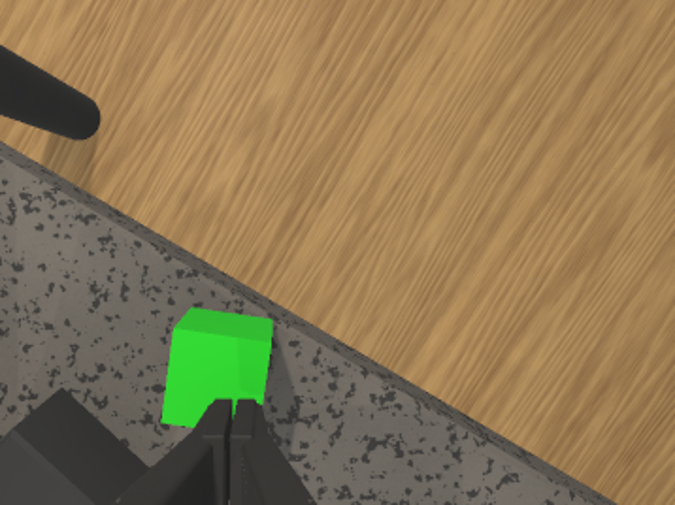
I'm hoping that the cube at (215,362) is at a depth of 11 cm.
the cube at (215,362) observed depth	13.1 cm
